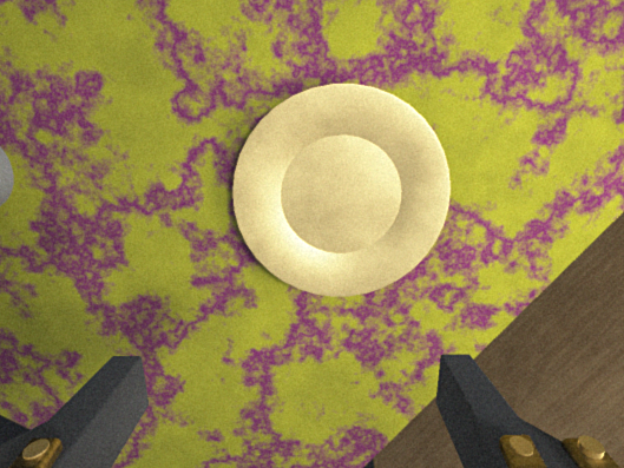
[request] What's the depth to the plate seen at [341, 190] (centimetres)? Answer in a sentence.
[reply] The plate seen at [341, 190] sits 37 cm from the camera.
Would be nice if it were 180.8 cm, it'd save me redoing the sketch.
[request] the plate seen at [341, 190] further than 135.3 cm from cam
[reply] no
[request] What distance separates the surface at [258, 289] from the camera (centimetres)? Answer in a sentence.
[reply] Relative to the camera, the surface at [258, 289] sits at a depth of 41.2 cm.
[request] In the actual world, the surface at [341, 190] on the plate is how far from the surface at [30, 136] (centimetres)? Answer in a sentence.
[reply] The direct distance between the surface at [341, 190] on the plate and the surface at [30, 136] works out to 31.8 cm.
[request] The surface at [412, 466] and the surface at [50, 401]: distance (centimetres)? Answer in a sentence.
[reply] The distance from the surface at [412, 466] to the surface at [50, 401] is 67.1 cm.
